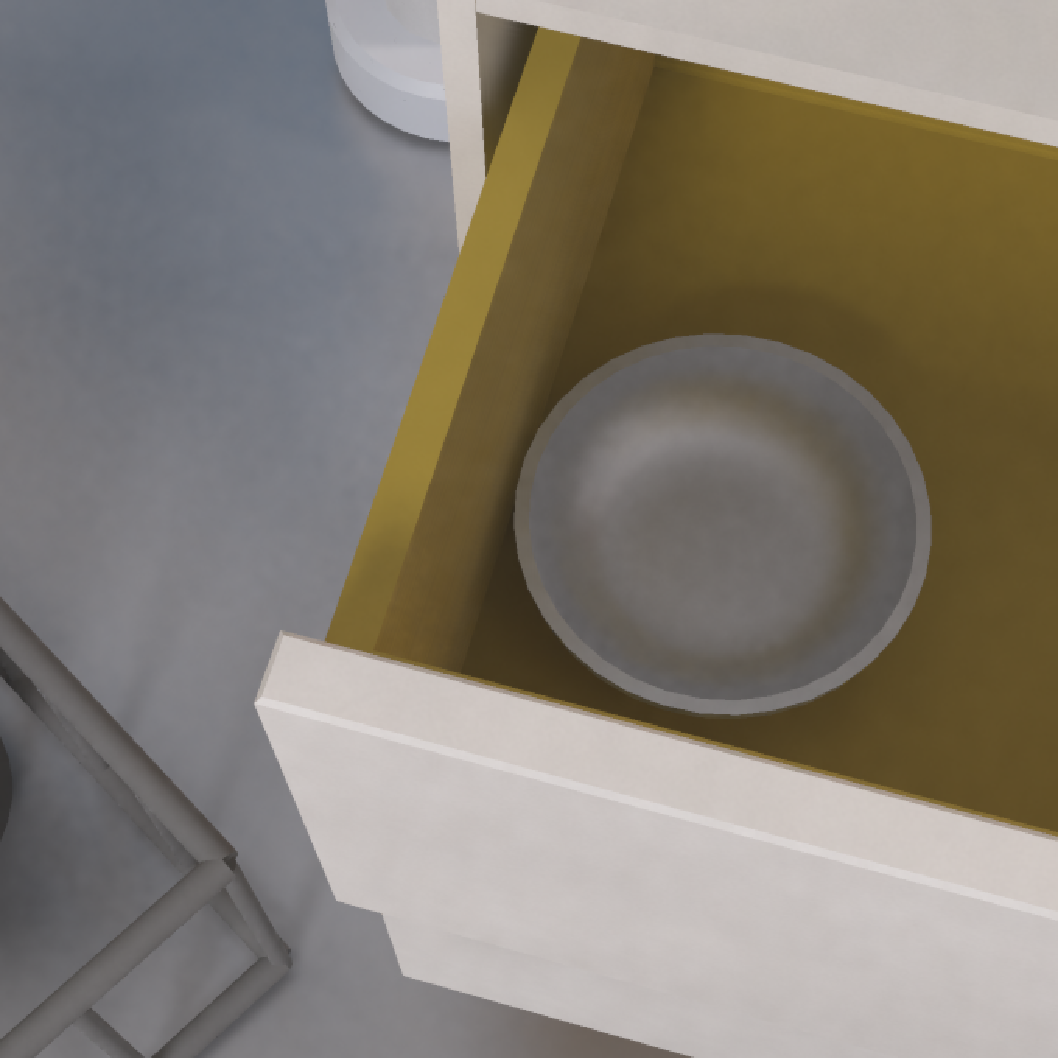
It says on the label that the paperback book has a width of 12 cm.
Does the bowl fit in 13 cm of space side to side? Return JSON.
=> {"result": true}
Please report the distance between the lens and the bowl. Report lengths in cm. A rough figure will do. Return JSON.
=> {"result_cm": 44}
